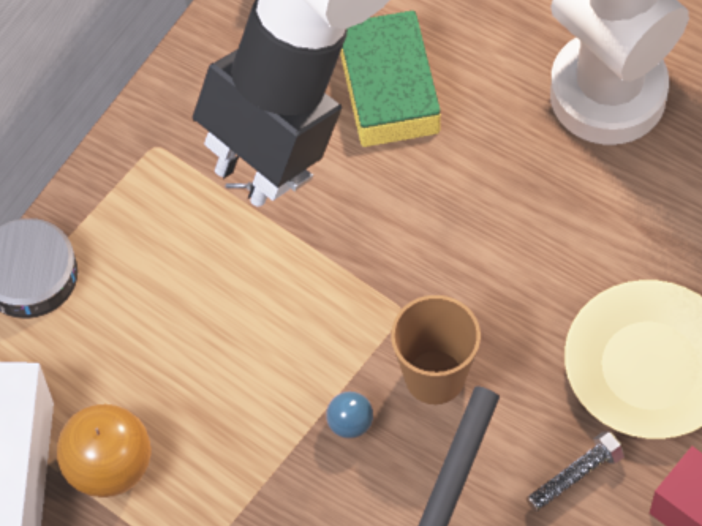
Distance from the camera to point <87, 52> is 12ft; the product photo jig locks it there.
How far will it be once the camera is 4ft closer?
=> 8ft
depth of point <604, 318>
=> 8.5ft
